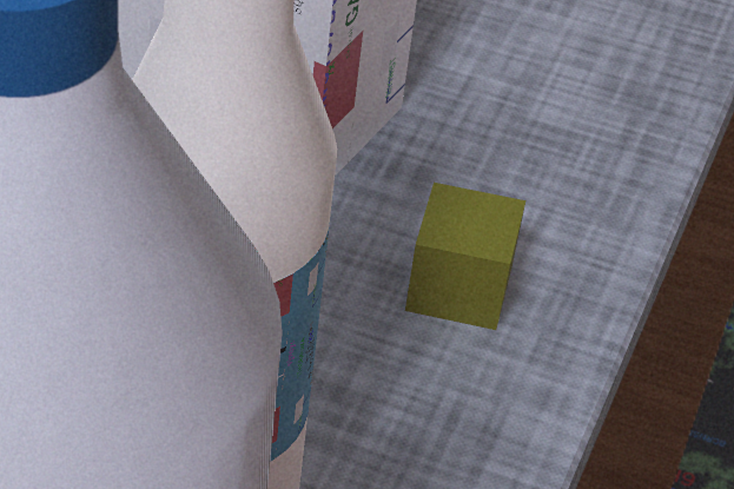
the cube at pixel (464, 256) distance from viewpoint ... 66.1 centimeters.
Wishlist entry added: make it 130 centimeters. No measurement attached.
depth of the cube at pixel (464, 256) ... 66.1 centimeters.
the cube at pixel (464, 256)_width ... 3.1 centimeters.
